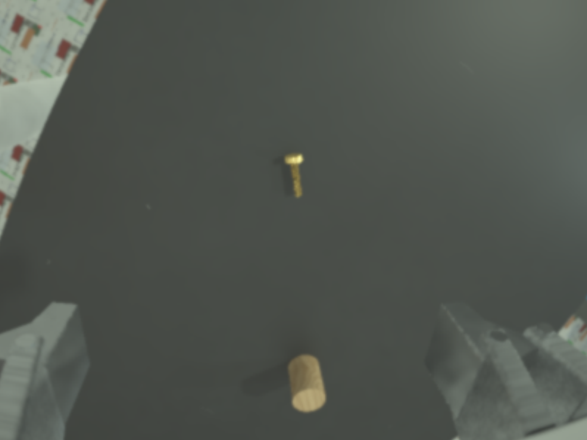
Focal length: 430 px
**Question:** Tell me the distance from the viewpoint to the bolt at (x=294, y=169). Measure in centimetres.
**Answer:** 30.1 cm

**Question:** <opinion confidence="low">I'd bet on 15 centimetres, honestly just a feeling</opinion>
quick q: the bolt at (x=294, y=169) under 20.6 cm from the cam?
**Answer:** no

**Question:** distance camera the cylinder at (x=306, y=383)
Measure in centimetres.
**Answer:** 34.1 cm

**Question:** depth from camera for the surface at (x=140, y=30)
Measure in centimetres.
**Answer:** 25.9 cm

